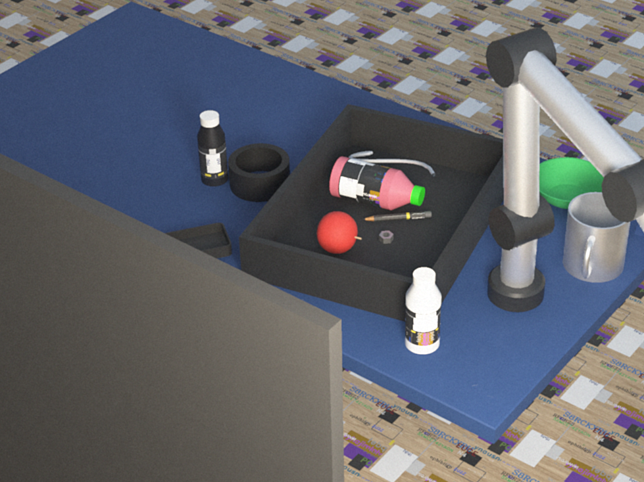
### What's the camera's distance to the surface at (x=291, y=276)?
Maybe 2.05 m.

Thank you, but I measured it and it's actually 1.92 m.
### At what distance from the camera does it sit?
It's 1.92 m away.

